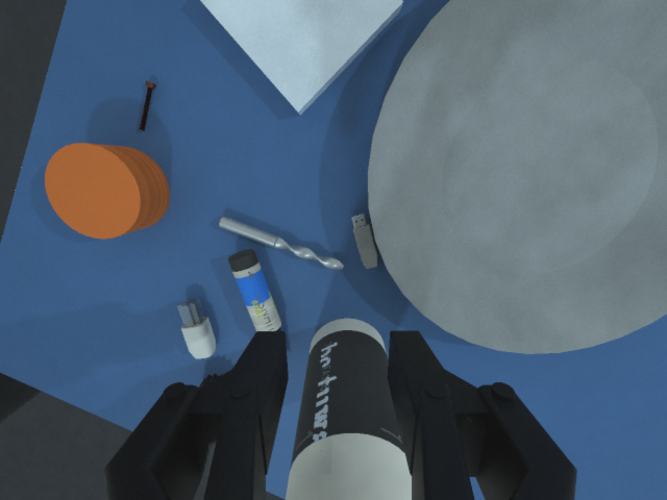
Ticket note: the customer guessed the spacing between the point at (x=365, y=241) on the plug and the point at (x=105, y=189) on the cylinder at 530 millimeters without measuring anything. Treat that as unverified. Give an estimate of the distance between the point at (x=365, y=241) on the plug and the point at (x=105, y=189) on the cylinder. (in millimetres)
142
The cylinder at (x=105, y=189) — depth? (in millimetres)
149
